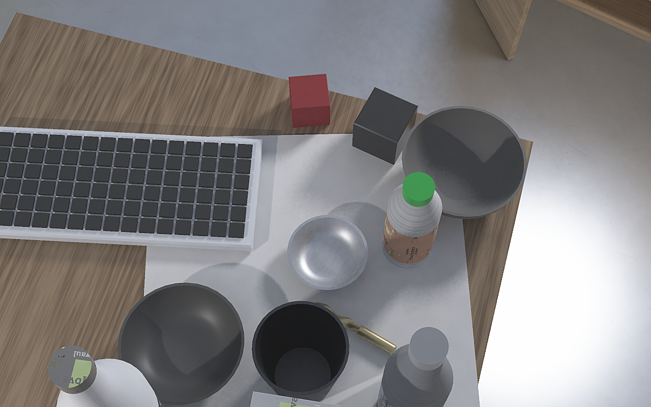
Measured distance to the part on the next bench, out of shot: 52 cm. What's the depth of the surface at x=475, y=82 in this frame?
Roughly 222 cm.

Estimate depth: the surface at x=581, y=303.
200 cm, roughly.

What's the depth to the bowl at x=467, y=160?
Maybe 106 cm.

